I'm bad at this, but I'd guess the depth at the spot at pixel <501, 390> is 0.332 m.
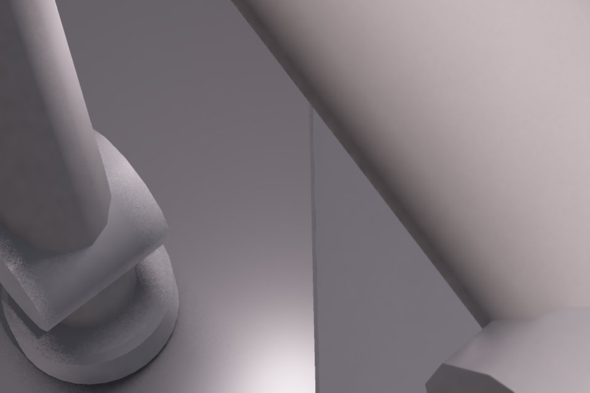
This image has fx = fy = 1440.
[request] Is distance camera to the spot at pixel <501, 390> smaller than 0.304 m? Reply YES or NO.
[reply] YES.
